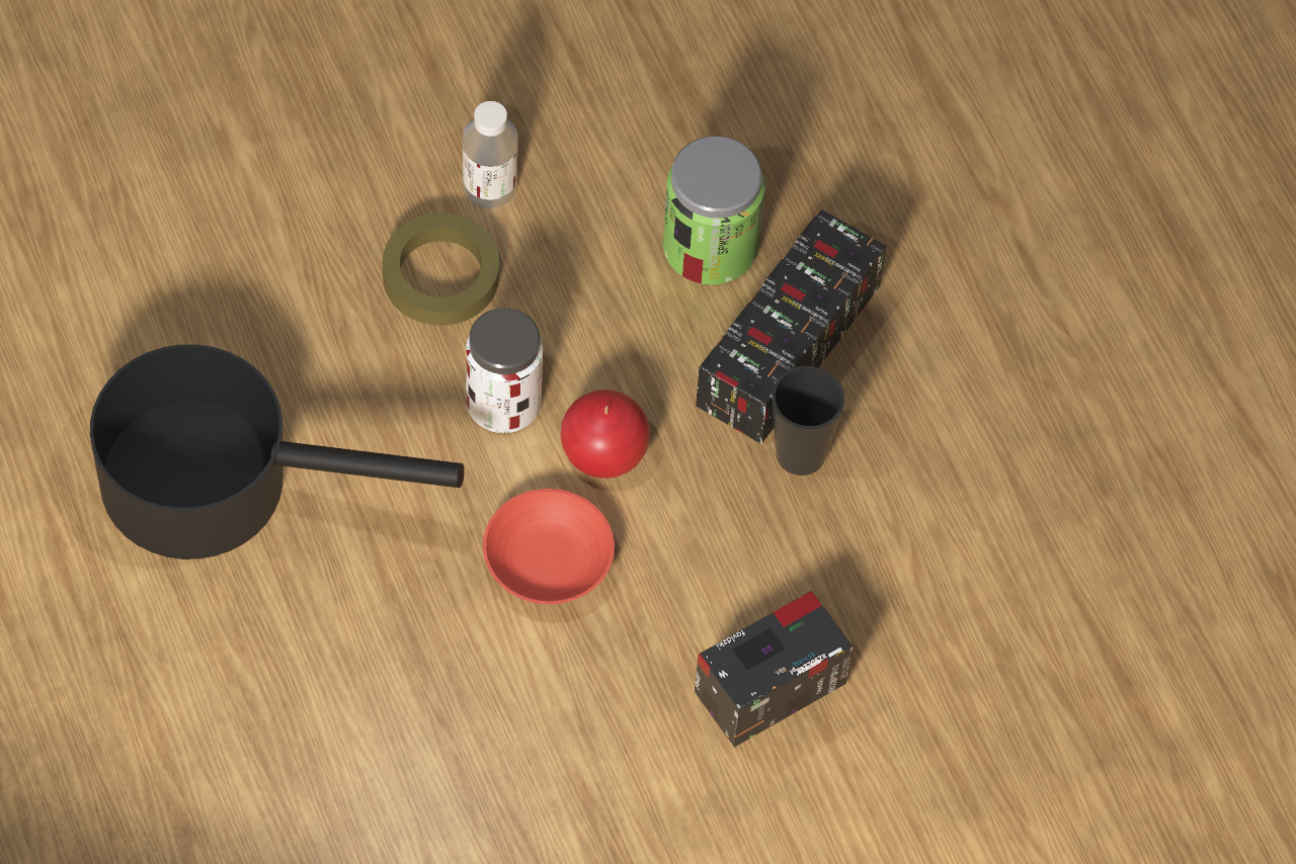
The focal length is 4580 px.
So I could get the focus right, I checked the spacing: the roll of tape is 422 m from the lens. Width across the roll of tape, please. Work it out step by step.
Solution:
422 m can't be right, so I'll go by the picture.
Distance from the camera ≈ 421.9 cm
Edge pixels: (383, 269), (498, 269)
Size in the image = 498 − 383 = 115 px
Physical size = distance from the camera × size in the image / focal length = 421.9 × 115 / 4580 = 10.6 cm
